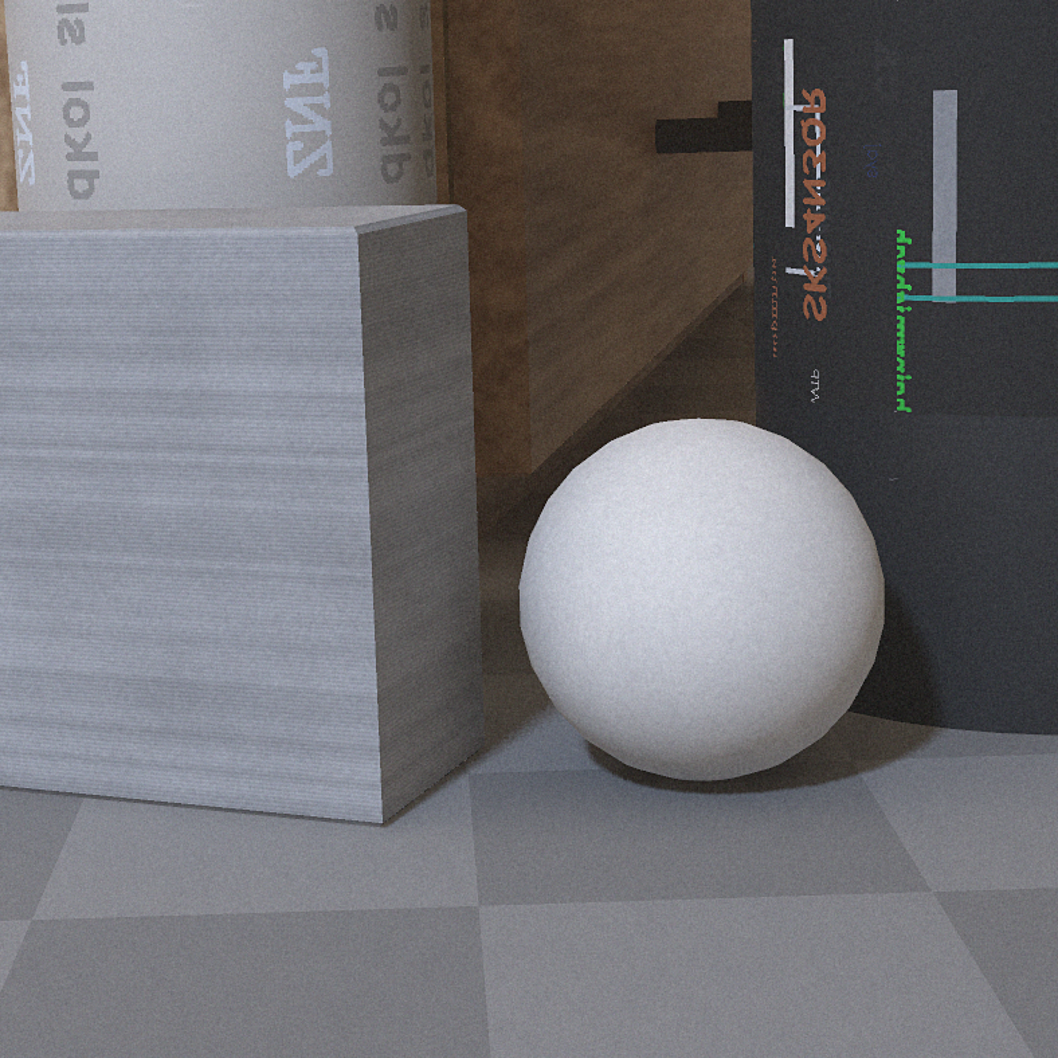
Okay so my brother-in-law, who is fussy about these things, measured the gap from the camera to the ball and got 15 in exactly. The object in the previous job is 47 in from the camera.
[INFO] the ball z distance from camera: 15 in.
